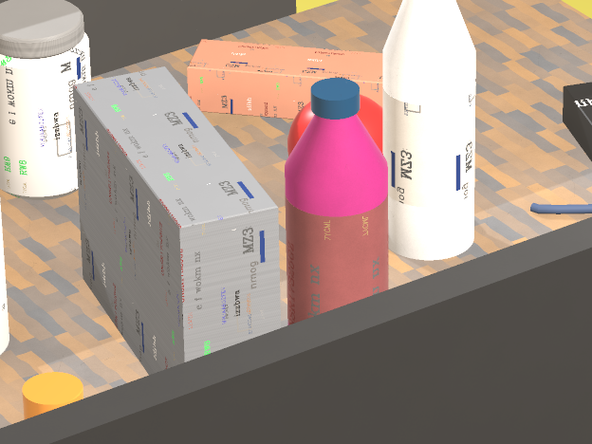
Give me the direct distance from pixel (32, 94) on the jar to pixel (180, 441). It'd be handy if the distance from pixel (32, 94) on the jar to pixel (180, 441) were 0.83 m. 1.03 m
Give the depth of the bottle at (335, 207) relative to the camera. 2.25 m
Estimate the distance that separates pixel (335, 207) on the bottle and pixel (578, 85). 0.36 m
